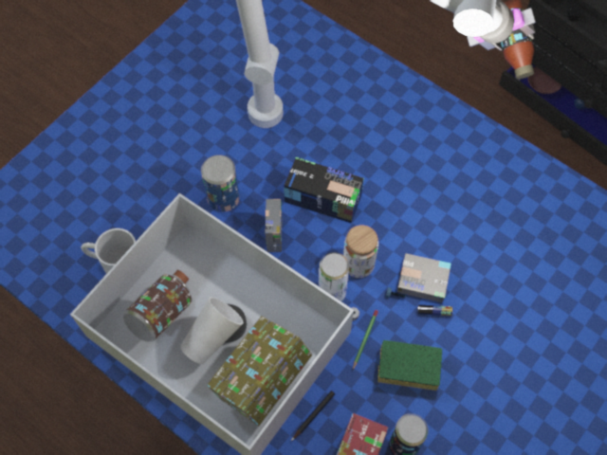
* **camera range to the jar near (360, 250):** 5 feet
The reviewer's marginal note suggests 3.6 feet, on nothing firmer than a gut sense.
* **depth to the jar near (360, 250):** 5 feet
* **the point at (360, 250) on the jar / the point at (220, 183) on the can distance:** 1 foot
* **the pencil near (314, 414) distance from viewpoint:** 4.9 feet
